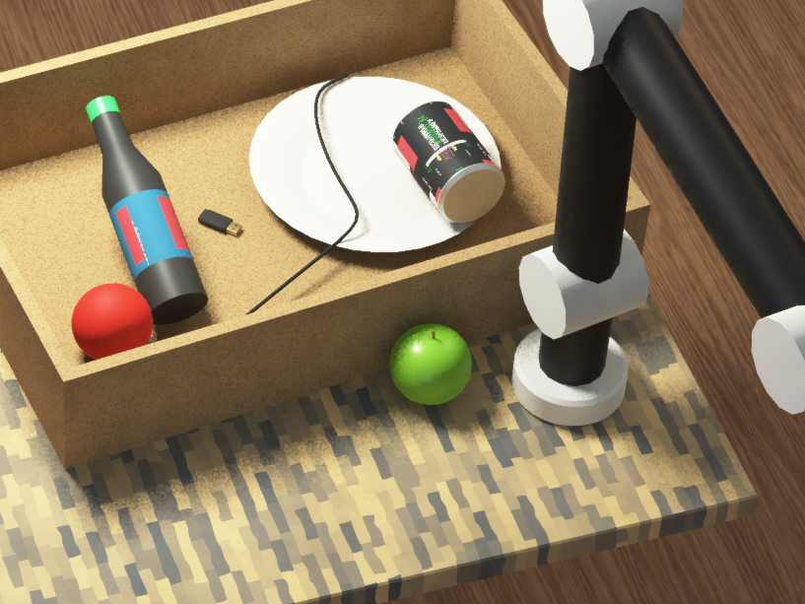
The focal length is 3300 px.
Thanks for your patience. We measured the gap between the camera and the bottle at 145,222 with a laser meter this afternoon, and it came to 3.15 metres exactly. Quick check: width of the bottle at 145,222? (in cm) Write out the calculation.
Depth ≈ 315.0 cm (your figure)
Endpoints: (111, 220), (168, 198)
Span in pixels = √((168 - 111)² + (220 - 198)²) = 61 px
Physical span = depth × span in pixels / focal length = 315.0 × 61 / 3300 = 5.8 cm
